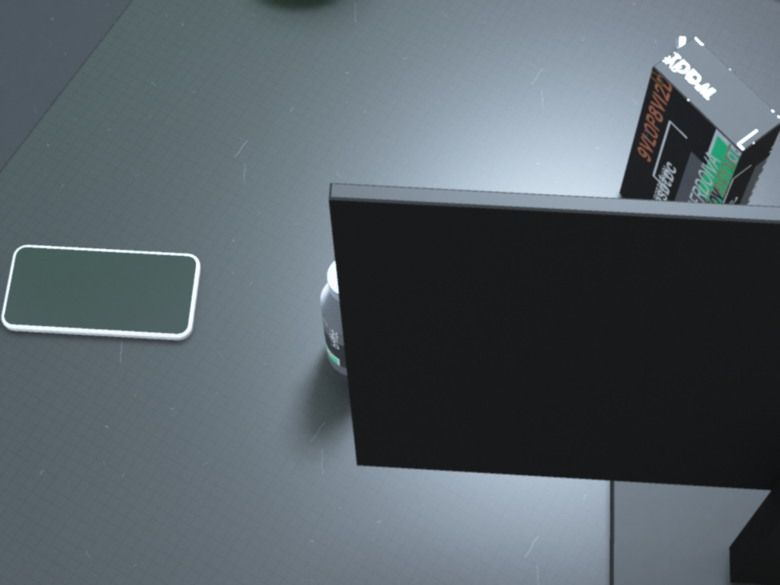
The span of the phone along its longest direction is 14.5 centimetres.
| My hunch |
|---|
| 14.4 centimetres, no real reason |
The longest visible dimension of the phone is 14.5 centimetres.
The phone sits 113.3 centimetres from the camera.
